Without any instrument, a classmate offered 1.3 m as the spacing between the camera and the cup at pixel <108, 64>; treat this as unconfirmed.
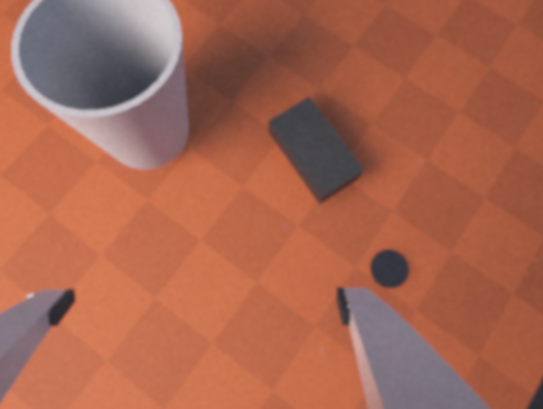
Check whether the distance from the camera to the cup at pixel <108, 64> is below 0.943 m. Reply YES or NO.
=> YES
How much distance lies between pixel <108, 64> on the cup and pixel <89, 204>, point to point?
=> 0.084 m
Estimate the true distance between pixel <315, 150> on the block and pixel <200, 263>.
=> 0.094 m
